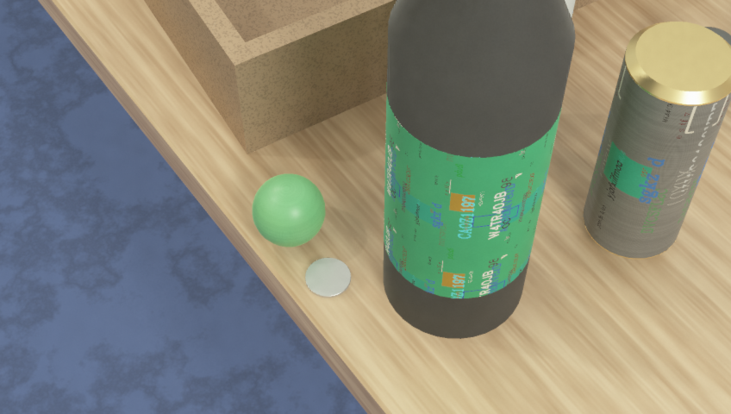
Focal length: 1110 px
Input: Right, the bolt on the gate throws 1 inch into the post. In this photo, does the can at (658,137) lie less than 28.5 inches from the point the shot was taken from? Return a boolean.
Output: true
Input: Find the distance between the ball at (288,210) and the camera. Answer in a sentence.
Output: The depth of the ball at (288,210) is 22.9 inches.
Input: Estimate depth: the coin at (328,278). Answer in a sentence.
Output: The coin at (328,278) has a depth from the camera of 23.5 inches.
